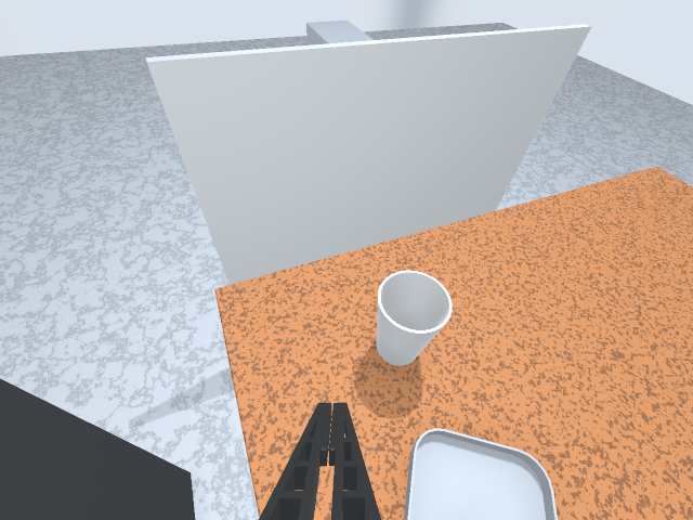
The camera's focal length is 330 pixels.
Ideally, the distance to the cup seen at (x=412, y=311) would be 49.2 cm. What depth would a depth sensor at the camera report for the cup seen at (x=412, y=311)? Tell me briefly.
Looks like 41.4 cm.
